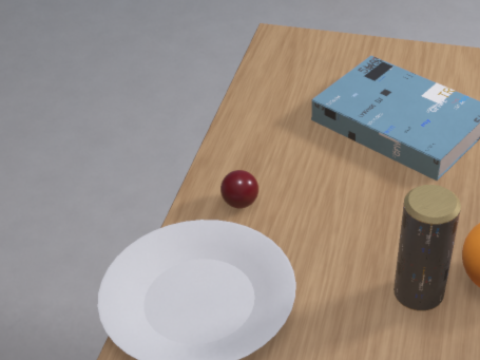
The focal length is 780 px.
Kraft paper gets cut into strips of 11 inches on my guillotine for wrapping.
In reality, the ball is 1.6 inches wide.
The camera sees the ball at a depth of 34.9 inches.
